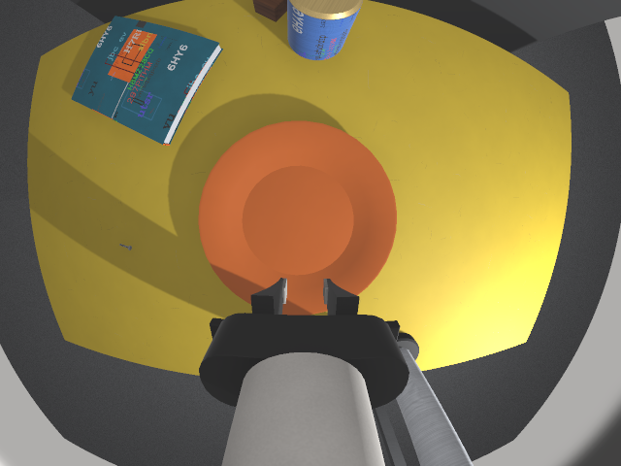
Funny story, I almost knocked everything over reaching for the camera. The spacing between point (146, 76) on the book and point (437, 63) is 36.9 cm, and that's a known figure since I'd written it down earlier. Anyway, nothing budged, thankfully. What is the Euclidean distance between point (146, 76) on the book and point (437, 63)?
36.9 cm
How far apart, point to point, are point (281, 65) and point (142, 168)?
21.1 cm
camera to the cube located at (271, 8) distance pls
20 cm
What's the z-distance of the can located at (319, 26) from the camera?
16.8 cm
